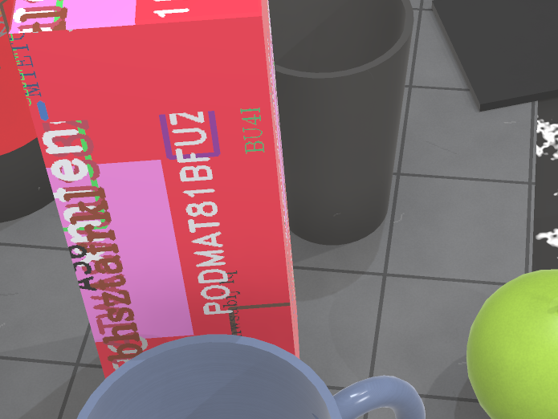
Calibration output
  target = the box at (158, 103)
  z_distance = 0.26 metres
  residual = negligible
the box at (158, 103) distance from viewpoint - 0.26 metres
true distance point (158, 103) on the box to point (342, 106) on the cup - 0.108 metres
